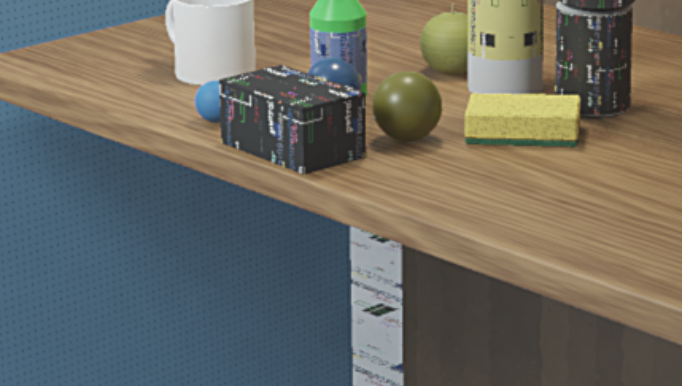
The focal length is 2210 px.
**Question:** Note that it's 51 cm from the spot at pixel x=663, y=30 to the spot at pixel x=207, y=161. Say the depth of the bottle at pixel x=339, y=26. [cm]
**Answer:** Approx. 168 cm.

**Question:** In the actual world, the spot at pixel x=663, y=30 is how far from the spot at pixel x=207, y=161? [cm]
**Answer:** 51 cm.

